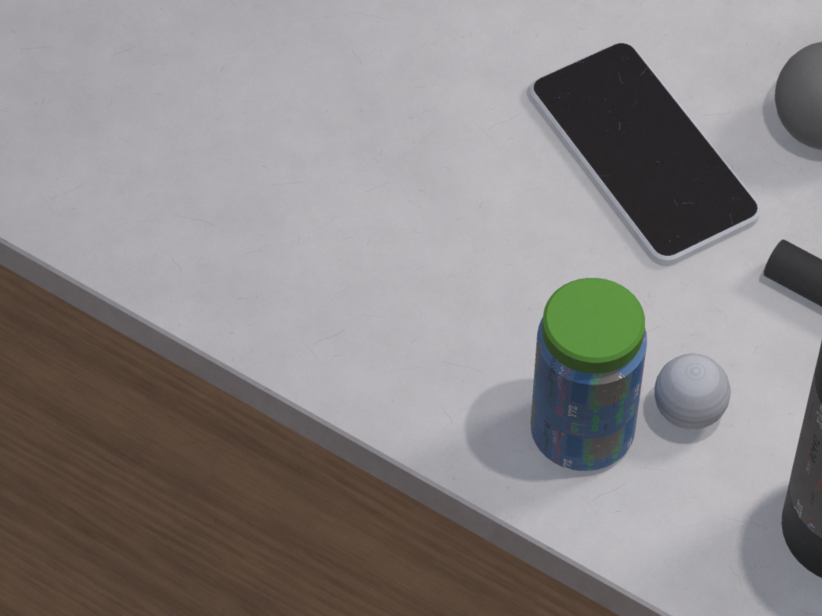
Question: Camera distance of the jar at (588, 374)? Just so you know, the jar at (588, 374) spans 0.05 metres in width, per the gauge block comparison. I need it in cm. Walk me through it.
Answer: Actual size ≈ 5.0 cm (your figure)
Edges: (535, 367), (641, 381)
Apparent size = √((641 − 535)² + (381 − 367)²) = 107 px
Focal length ≈ 2780 px
Depth = focal length × actual size ÷ apparent size = 2780 × 5.0 ÷ 107 = 129.9 cm
